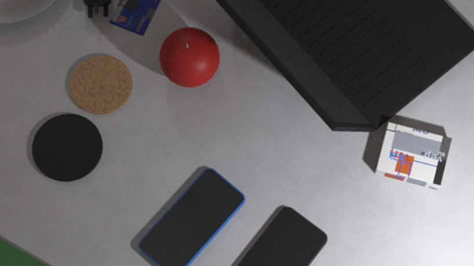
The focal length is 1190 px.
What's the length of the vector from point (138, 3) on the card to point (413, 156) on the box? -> I get 0.45 m.
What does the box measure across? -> Just about 0.09 m.
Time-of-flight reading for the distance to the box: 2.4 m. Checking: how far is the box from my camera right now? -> That's 2.4 m.
